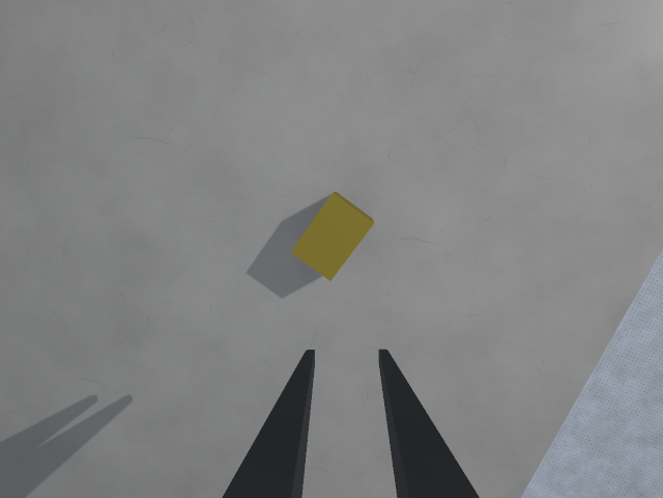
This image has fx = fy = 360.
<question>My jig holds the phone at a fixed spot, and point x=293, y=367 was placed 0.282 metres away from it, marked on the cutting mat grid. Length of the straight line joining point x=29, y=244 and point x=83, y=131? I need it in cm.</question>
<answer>approximately 10 cm</answer>
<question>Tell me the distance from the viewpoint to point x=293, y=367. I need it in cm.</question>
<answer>28.2 cm</answer>
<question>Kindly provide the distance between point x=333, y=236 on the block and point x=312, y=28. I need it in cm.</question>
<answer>approximately 13.6 cm</answer>
